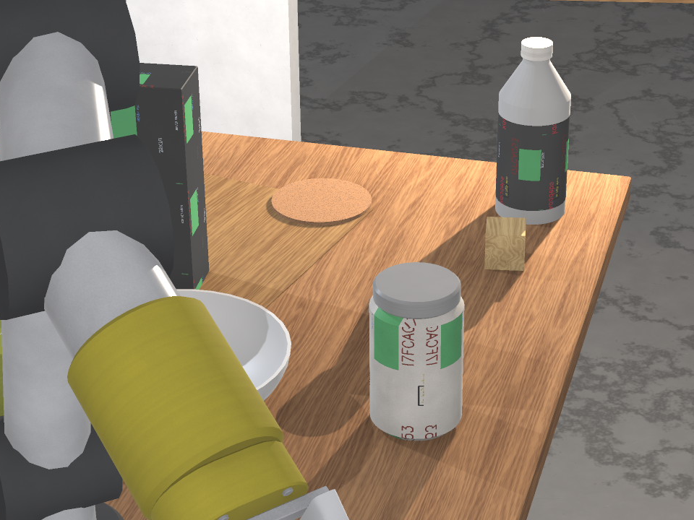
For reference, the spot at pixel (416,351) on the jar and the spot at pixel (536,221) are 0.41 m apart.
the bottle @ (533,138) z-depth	1.649 m
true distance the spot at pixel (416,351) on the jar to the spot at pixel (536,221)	0.41 m
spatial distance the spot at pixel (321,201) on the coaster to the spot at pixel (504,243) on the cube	0.221 m
